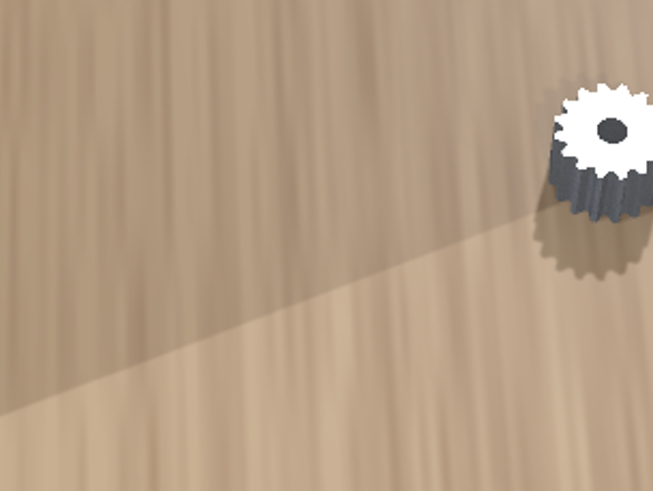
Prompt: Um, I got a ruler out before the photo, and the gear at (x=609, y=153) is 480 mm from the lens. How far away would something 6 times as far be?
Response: It works out to 2880 mm.

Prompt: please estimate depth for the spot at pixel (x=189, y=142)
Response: The camera is 493 mm from the spot at pixel (x=189, y=142).

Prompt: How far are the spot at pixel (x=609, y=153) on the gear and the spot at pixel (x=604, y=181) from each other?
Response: I get 4 mm.

